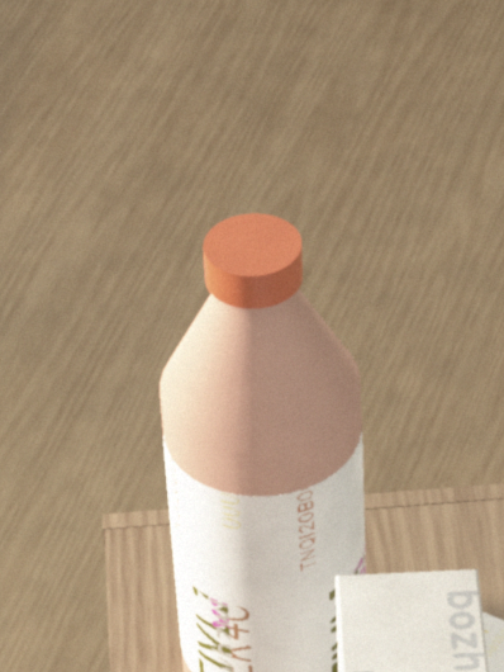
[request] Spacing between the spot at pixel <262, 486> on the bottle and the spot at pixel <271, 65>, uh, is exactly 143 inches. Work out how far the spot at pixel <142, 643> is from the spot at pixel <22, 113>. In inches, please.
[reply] 135.4
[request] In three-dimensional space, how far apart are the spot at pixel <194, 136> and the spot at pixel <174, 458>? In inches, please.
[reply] 136.5
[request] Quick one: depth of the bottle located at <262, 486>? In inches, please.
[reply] 48
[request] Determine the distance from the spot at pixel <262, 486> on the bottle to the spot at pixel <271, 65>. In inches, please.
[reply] 143
